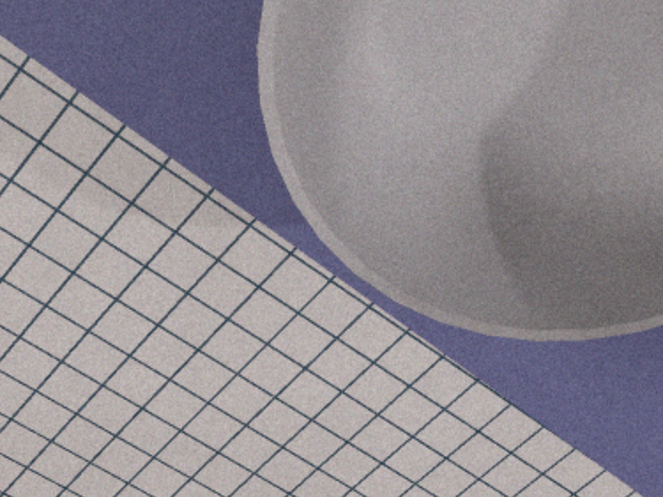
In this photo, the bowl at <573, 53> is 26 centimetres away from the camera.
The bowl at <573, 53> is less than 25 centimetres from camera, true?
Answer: nope
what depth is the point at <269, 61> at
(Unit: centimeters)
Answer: around 22 centimetres
